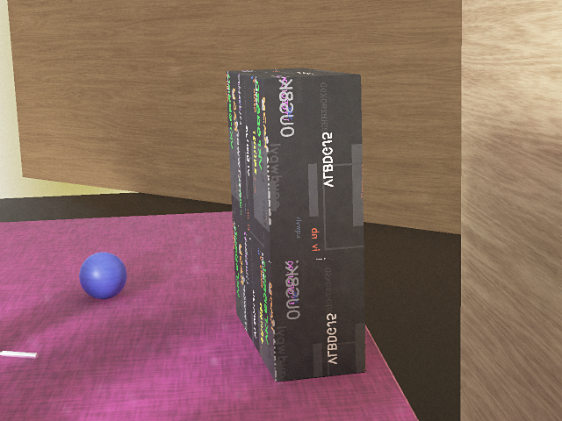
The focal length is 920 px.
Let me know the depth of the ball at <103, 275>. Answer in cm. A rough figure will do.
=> 76 cm or so.
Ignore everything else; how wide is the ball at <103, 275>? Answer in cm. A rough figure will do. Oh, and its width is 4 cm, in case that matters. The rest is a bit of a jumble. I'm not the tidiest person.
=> 4 cm wide.
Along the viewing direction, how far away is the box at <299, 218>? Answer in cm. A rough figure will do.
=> That's 58 cm.
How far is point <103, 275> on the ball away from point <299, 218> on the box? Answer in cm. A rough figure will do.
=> I get 26 cm.
